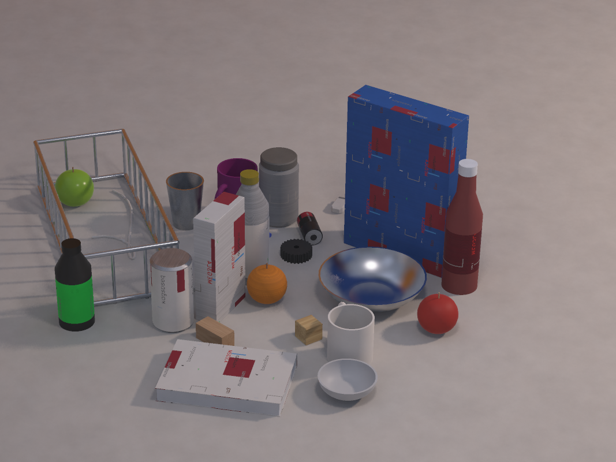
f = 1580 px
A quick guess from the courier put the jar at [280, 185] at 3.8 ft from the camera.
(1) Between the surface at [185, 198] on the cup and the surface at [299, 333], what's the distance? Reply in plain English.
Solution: I'd say 1.3 ft.
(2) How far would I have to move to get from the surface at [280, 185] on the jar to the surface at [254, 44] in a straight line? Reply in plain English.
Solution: 2.6 ft or so.
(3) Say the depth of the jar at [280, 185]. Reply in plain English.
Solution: 9 ft or so.
